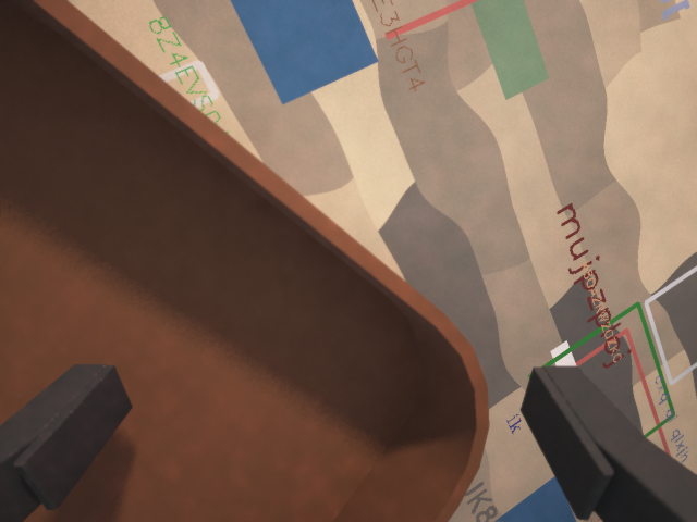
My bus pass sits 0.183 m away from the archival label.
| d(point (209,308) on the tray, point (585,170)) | 0.153 m. |
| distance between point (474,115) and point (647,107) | 0.082 m. |
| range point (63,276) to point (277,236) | 0.061 m. |
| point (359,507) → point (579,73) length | 0.183 m. |
